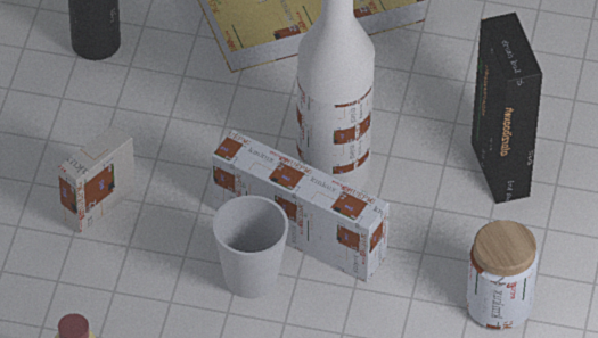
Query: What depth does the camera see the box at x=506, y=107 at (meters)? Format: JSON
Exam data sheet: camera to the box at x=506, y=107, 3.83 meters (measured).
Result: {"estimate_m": 3.83}
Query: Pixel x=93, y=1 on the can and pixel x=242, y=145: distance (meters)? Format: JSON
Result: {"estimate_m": 0.29}
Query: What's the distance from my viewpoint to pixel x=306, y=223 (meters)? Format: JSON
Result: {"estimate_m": 3.88}
